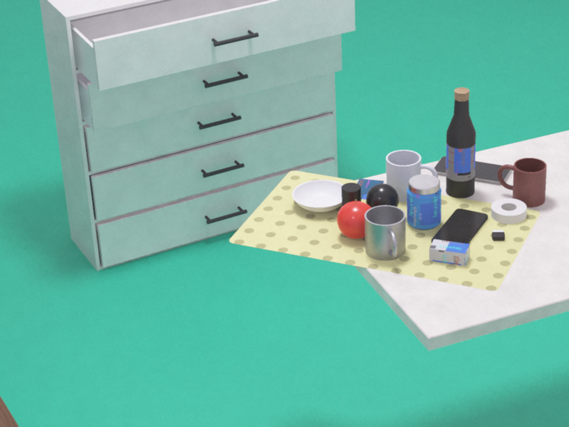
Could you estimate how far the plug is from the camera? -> 2.95 m
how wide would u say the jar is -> 0.07 m
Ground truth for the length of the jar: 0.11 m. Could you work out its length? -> 0.11 m
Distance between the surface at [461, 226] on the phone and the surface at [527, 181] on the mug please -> 0.17 m
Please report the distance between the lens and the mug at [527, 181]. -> 3.06 m
